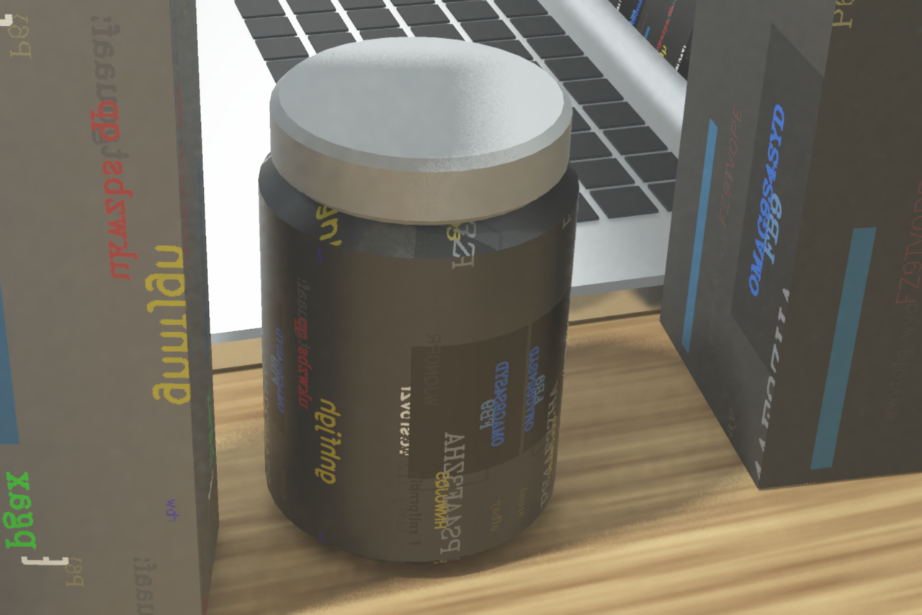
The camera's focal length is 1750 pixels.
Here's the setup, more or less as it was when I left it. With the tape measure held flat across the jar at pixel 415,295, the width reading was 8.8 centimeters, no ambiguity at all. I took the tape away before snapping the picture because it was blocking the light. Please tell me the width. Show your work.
Physical span ≈ 8.8 cm (given)
There's nothing to calculate: the width is 8.8 cm.
